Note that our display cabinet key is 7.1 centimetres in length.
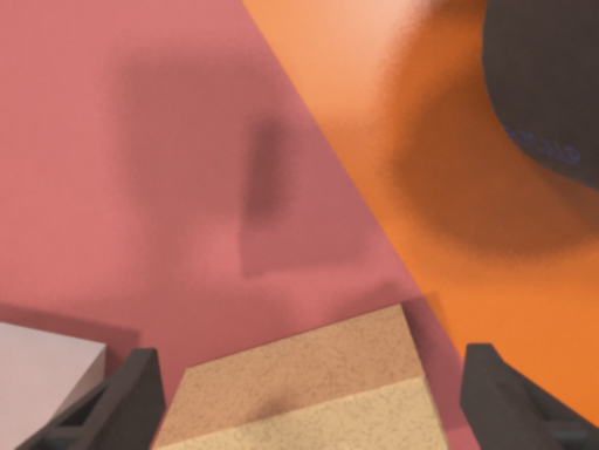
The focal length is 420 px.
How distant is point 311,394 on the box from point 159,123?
7.9 centimetres.
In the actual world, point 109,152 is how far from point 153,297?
4.4 centimetres.
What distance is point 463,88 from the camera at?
10.3 centimetres.
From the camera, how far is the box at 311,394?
10.4 centimetres.
